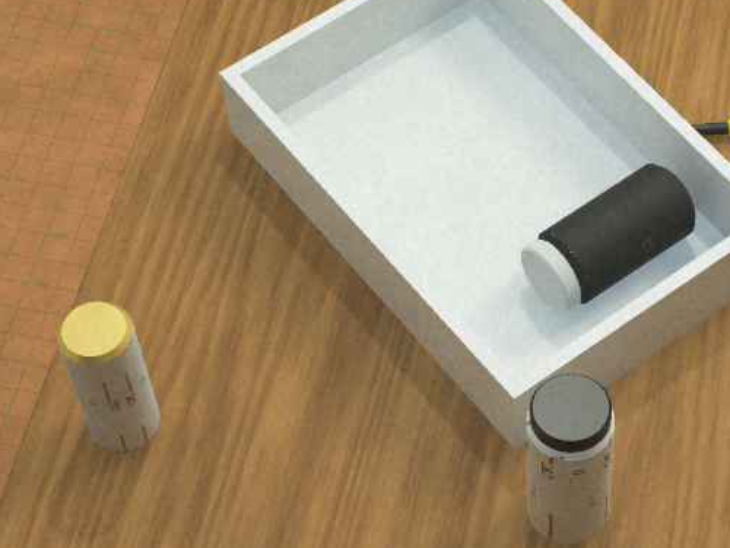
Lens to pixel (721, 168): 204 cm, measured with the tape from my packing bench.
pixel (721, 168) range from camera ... 204 cm.
